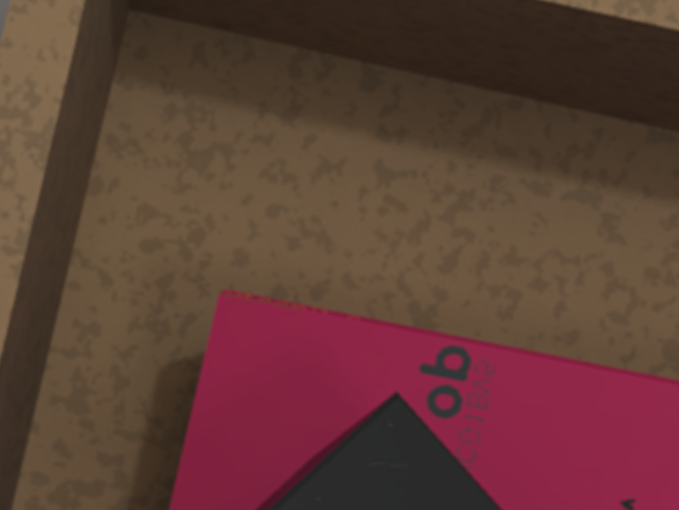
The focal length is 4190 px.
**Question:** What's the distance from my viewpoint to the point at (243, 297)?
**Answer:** Relative to the camera, the point at (243, 297) sits at a depth of 632mm.

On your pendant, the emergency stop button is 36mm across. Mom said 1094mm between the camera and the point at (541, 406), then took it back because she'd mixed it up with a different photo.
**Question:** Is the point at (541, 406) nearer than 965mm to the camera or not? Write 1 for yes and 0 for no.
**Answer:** 1

